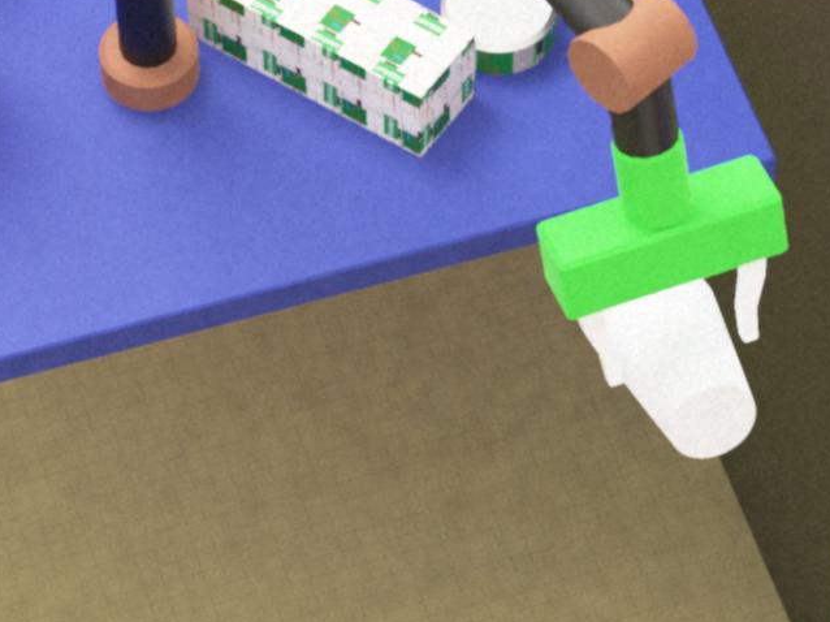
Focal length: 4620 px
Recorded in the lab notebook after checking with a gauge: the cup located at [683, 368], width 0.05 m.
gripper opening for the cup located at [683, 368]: 0.05 m.
